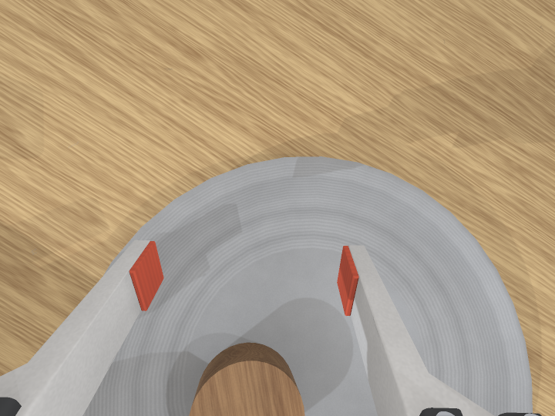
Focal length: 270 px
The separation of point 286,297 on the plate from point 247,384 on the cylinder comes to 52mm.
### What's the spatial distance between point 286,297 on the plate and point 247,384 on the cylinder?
52mm

